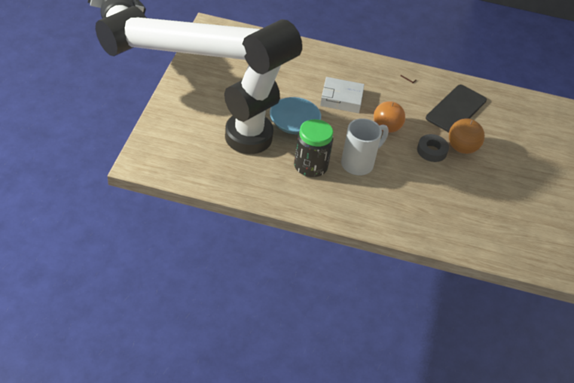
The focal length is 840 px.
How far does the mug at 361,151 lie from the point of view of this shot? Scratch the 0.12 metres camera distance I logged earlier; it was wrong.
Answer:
1.68 metres
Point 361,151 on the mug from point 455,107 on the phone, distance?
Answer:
0.33 metres
